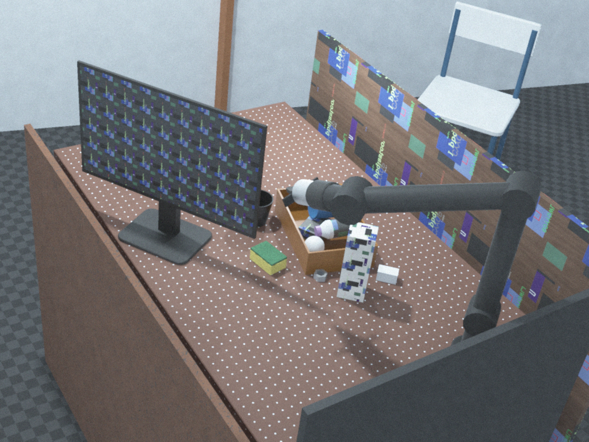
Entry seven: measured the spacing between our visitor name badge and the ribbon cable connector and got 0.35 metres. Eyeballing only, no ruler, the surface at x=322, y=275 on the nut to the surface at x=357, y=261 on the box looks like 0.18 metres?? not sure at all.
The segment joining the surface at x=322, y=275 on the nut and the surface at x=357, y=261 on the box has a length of 0.15 metres.
